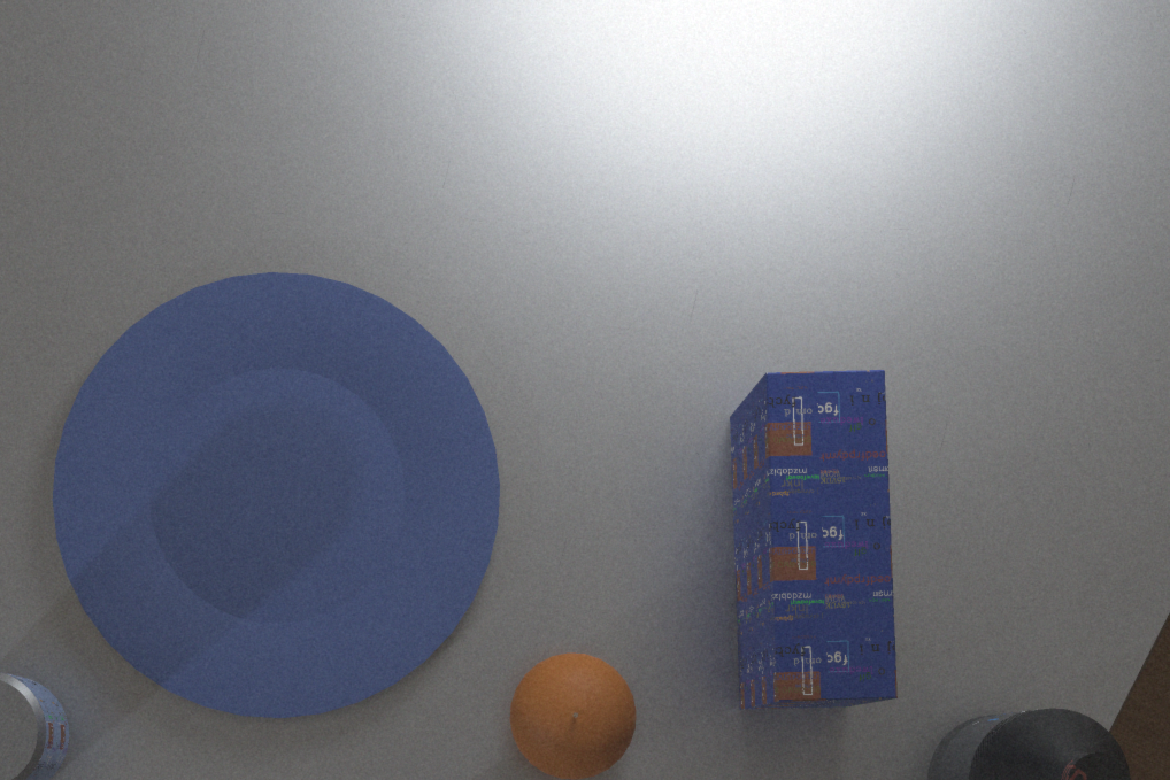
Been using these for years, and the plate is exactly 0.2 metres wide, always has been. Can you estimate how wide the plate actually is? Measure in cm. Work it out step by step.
True size = 20.0 cm (as stated)
There's nothing to calculate: the width is 20.0 cm.
